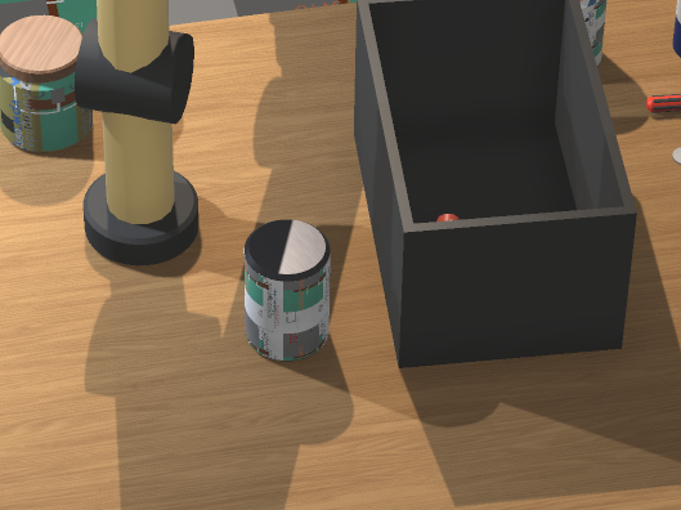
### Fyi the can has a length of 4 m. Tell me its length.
I think there's been a mix-up: it looks like 0.13 m, not 4 m.

